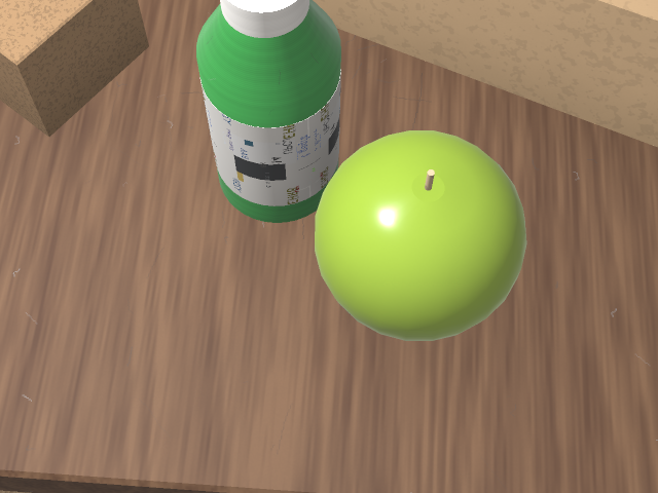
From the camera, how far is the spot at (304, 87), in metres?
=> It's 0.354m away.
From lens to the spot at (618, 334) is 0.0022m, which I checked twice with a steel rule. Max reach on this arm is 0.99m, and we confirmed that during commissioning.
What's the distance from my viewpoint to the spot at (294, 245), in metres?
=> About 0.427m from the camera.
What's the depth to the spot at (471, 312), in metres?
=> It's 0.364m away.
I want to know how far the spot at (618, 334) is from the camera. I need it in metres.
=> It looks closer to 0.41m, so I'd double-check that 0.0022m.
